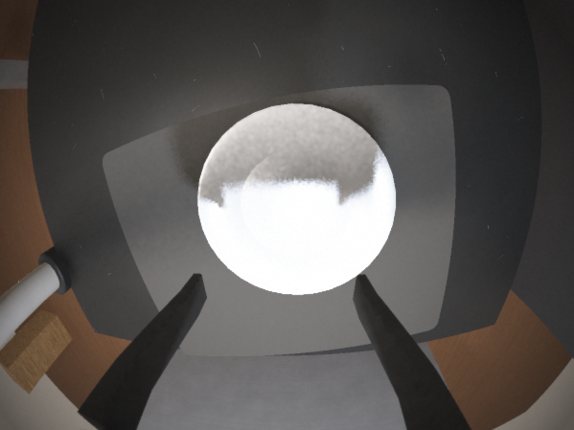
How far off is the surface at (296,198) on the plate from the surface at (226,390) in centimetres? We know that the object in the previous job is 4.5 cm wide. Close to 56.8 cm.
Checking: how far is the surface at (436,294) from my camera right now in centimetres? I'd say 28.8 cm.
